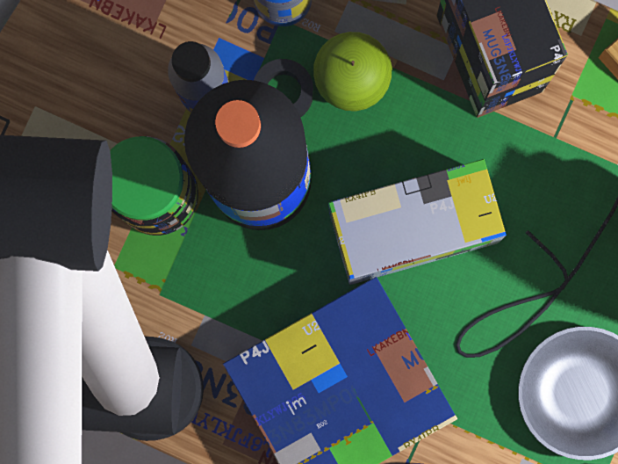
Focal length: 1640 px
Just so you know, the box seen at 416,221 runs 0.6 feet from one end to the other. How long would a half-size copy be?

Going by the figure you gave, it's 0.3 feet.

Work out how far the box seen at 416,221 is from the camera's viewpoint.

The camera is 6 feet from the box seen at 416,221.

